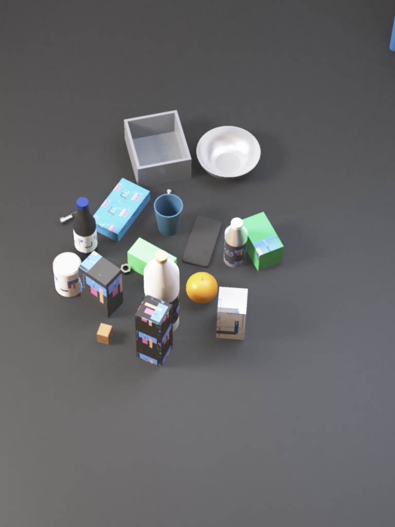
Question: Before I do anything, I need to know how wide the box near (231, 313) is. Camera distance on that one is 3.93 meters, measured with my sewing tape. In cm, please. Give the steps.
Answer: Distance from the camera ≈ 393.0 cm (from the question)
Edge pixels: (217, 312), (245, 314)
Size in the image = √((245 − 217)² + (314 − 312)²) = 28 px
Focal length ≈ 1550 px
Actual size = distance from the camera × size in the image / focal length = 393.0 × 28 / 1550 = 7.1 cm
